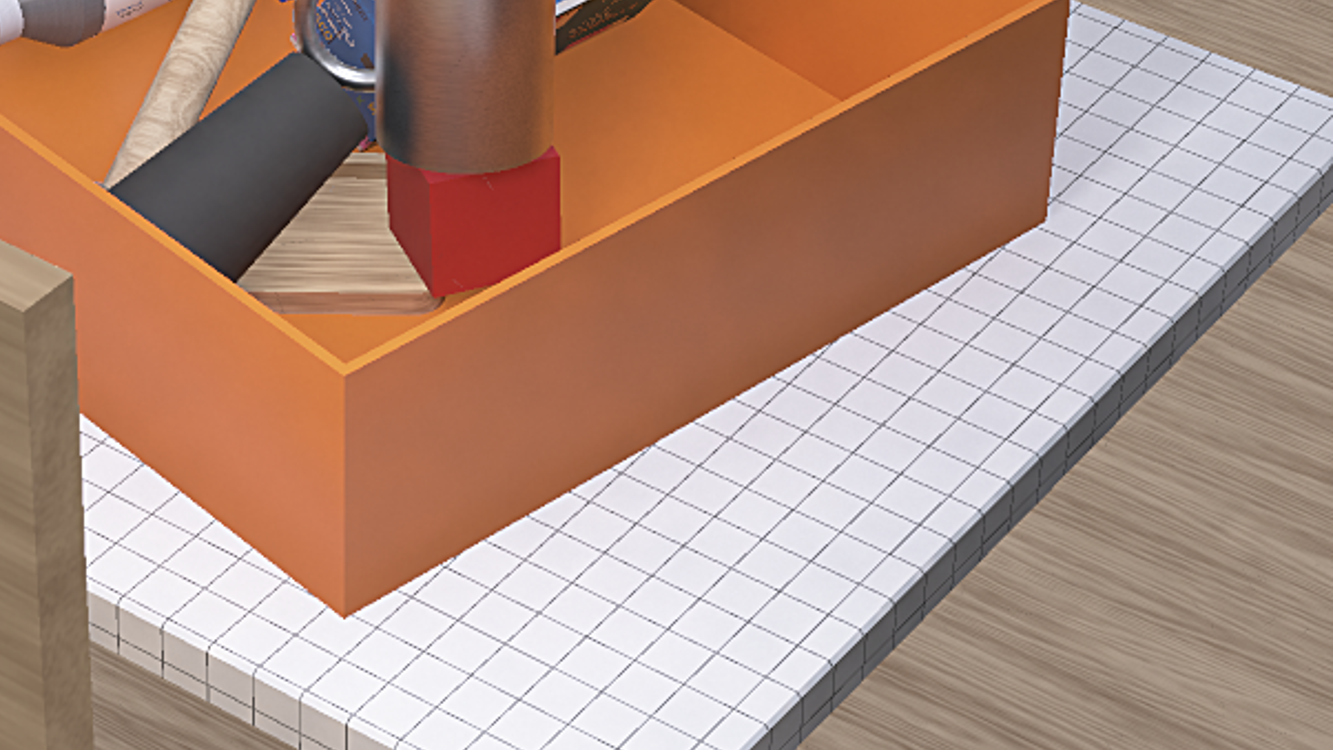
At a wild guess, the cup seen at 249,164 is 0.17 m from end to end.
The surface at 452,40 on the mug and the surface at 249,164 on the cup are 0.1 m apart.
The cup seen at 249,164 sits 1.82 m from the camera.
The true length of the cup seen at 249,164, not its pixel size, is 0.1 m.
